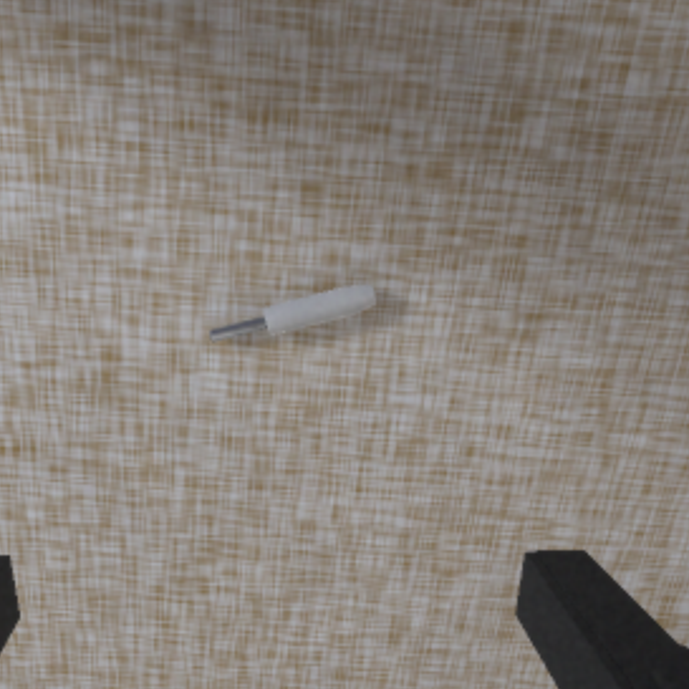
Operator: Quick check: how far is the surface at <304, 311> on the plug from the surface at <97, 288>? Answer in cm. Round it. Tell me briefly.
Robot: Roughly 6 centimeters in a straight line.
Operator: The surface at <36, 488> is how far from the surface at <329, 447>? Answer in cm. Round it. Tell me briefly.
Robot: About 10 centimeters, straight-line.
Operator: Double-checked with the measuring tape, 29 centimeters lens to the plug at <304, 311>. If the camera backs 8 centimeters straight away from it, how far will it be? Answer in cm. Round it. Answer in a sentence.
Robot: That would be 37 centimeters.
